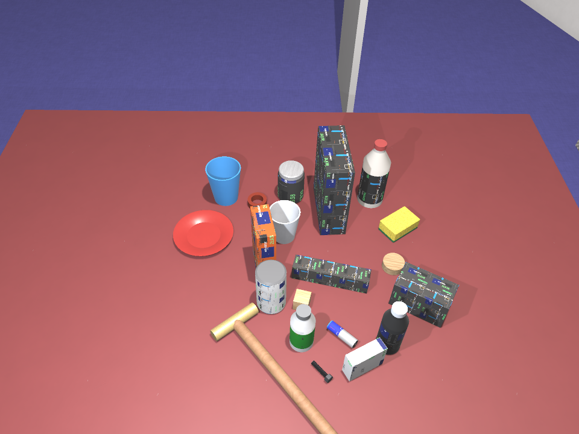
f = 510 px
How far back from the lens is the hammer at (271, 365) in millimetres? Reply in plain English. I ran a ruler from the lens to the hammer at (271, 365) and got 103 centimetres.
The distance between the lens and the hammer at (271, 365) is 1030 mm.
